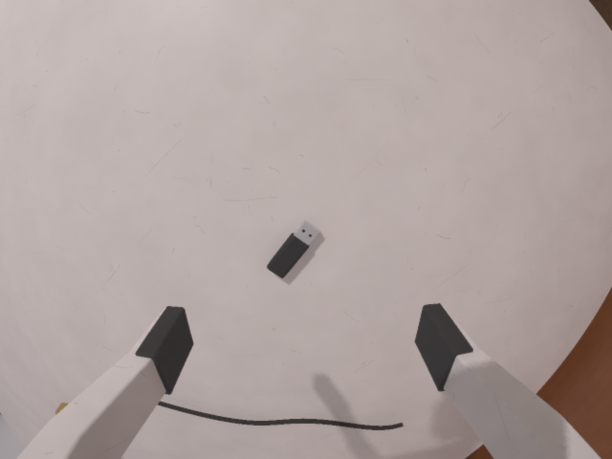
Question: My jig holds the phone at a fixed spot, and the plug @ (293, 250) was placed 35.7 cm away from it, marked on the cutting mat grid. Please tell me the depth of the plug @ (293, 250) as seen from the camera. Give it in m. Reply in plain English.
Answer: Relative to the camera, the plug @ (293, 250) sits at a depth of 0.357 metres.

